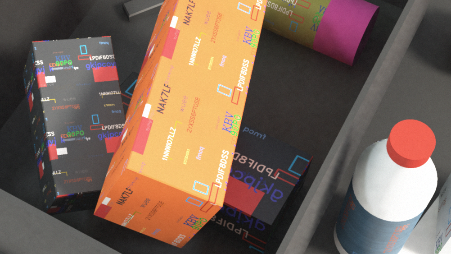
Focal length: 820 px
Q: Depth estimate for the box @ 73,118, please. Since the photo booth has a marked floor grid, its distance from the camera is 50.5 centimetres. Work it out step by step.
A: Distance from the camera ≈ 50.5 cm (given)
No estimate is needed, so the answer is 50.5 cm.
